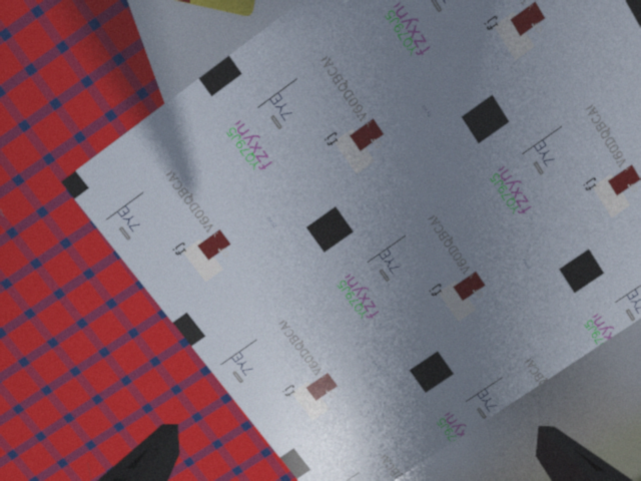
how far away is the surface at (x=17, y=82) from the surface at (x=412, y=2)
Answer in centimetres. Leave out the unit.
17
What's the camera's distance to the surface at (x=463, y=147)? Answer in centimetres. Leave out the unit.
20
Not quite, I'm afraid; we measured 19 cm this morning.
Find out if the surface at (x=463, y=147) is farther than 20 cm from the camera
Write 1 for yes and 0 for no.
0
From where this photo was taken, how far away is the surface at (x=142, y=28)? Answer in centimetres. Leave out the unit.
18
